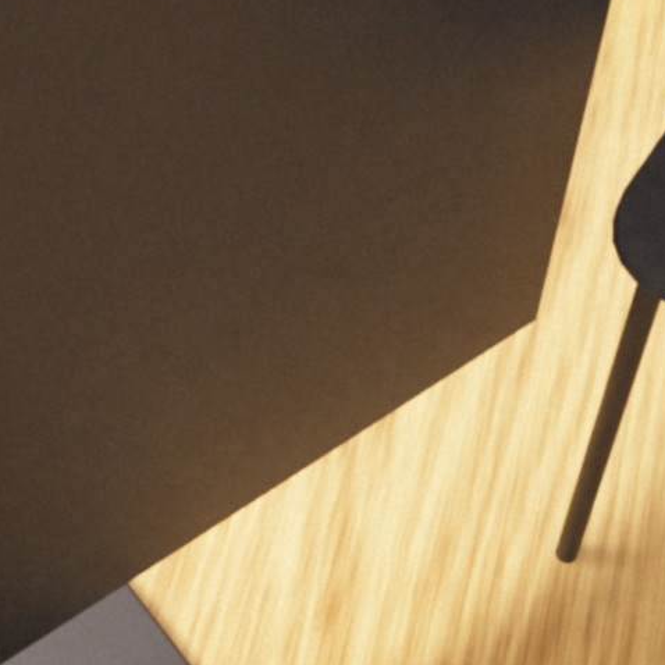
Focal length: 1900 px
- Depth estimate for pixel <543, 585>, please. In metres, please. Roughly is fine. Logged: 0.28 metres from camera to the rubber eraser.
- 0.79 metres, roughly.
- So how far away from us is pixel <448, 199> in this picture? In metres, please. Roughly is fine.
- Roughly 0.62 metres from the viewpoint.
